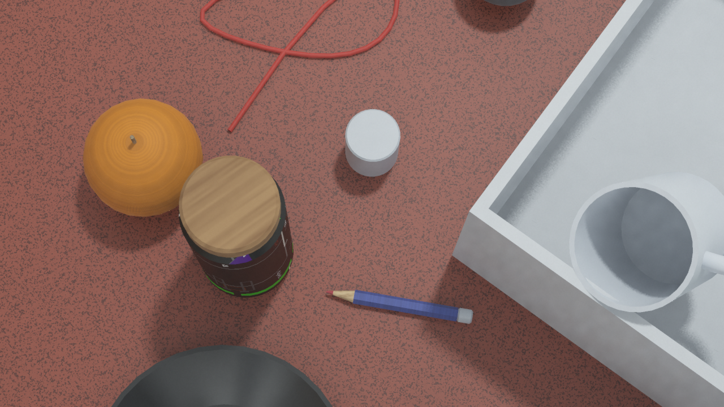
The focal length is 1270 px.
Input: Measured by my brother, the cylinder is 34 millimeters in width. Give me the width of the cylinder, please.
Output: 34 millimeters
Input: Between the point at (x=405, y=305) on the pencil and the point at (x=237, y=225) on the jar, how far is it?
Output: 161 millimeters
